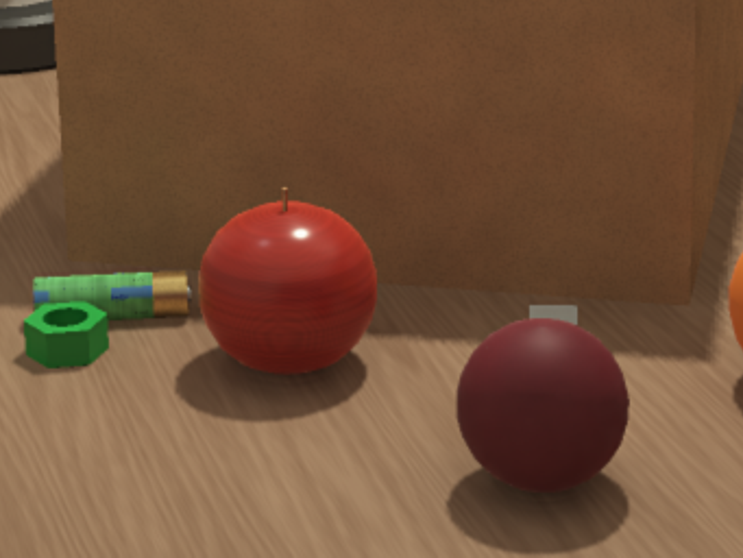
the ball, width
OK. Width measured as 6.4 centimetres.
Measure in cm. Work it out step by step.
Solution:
True size ≈ 6.4 cm (given)
So the width is 6.4 cm.
